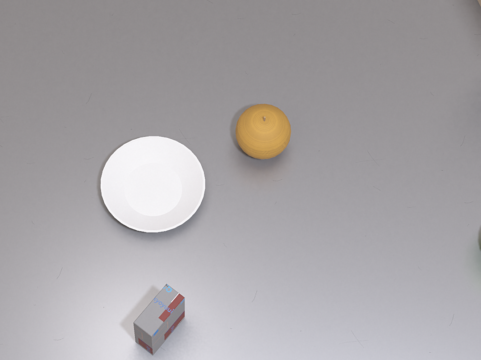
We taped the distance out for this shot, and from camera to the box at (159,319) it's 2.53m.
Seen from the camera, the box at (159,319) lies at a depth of 2.53m.
